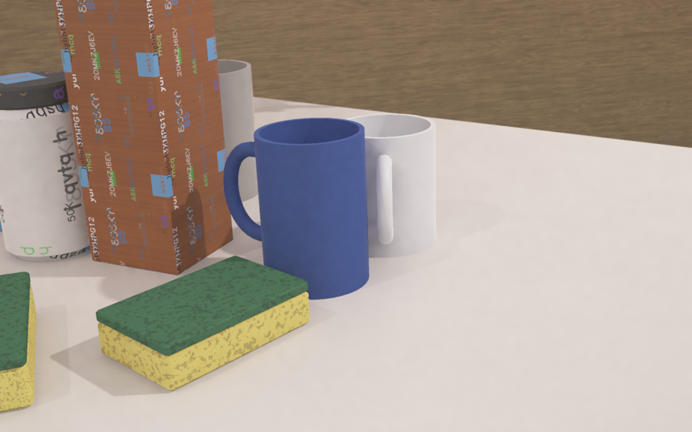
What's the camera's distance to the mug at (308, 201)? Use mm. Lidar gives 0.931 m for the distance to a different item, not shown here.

505 mm

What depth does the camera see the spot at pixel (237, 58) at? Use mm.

3102 mm

